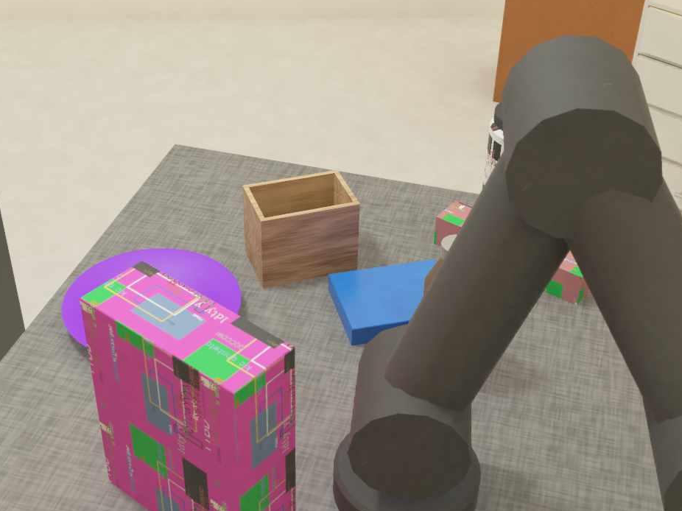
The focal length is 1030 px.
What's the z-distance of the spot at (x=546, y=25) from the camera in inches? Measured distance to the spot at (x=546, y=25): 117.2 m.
Roughly 117.2 inches. The 117.2 m figure must have the wrong number or unit.
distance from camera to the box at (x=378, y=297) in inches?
about 42.5 inches
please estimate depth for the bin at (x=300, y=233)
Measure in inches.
about 43.2 inches
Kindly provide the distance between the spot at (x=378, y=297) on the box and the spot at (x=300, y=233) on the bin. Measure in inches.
about 4.3 inches
